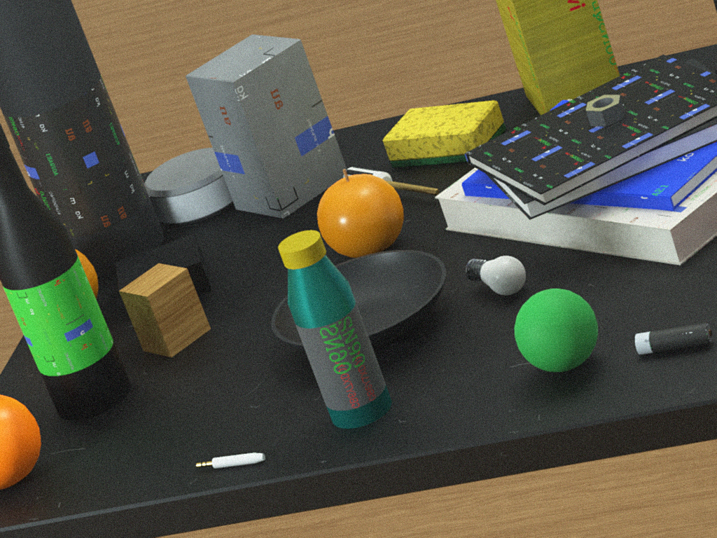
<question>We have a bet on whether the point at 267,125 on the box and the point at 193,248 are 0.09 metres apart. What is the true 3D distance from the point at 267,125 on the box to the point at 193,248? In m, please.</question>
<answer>0.13 metres</answer>
